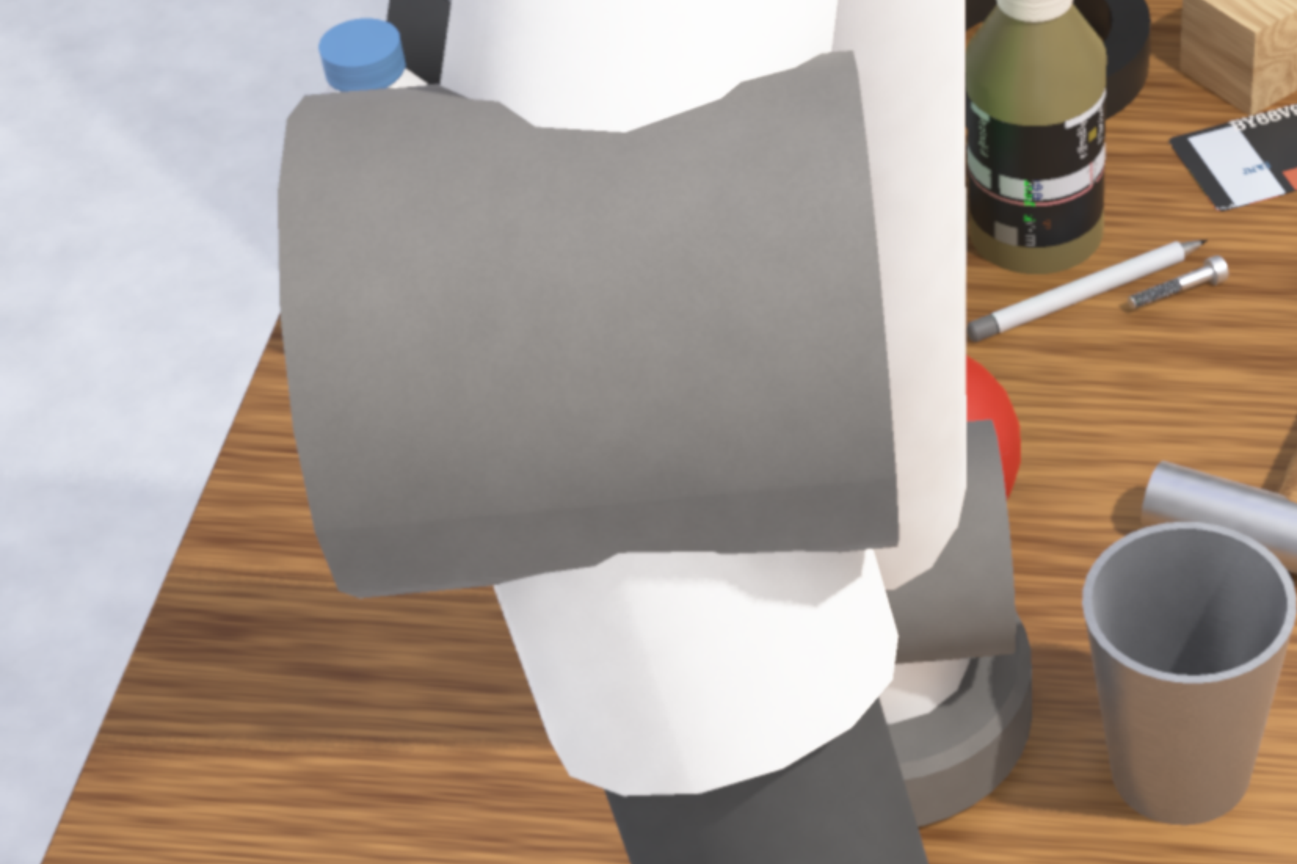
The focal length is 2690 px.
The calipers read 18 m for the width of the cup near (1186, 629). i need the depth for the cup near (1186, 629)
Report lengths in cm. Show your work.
18 m can't be right, so I'll go by the picture.
Real span ≈ 6.4 cm
Opposite edges: (1090, 646), (1273, 697)
Span in pixels = sqrt((1273 - 1090)^2 + (697 - 646)^2) = 190 px
Depth = focal length * real span / span in pixels = 2690 * 6.4 / 190 = 90.6 cm
